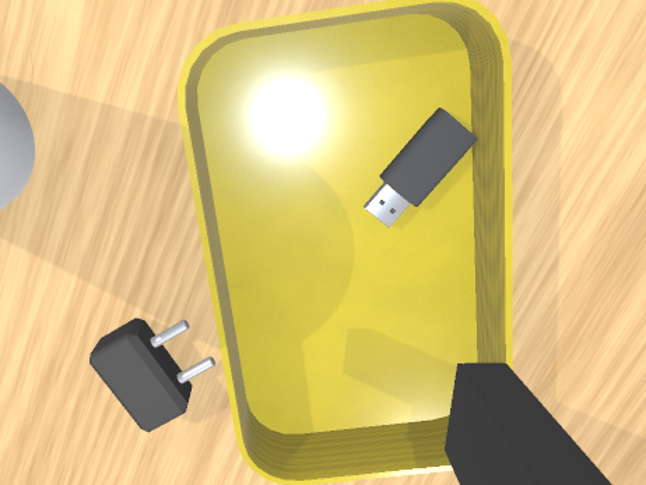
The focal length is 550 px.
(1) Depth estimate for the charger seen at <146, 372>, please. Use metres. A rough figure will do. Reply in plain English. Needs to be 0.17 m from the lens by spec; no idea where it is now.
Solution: Close to 0.21 m.
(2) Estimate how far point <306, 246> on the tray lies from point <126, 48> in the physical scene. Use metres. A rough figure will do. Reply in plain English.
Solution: approx 0.1 m
